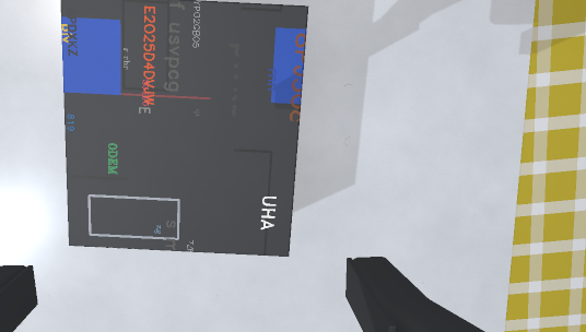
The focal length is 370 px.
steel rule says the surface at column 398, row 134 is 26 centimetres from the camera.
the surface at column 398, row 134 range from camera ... 26 centimetres
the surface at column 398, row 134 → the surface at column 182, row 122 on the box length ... 15 centimetres
